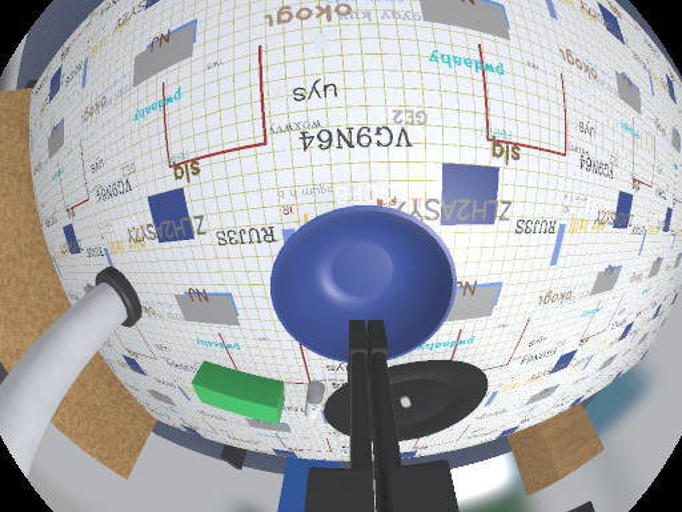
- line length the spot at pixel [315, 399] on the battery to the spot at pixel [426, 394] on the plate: 5.8 inches
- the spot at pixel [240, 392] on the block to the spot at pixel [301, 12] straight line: 15.1 inches
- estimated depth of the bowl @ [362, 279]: 7.8 inches
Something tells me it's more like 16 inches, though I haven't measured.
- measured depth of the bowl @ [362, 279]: 7.8 inches
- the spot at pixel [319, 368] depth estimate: 10 inches
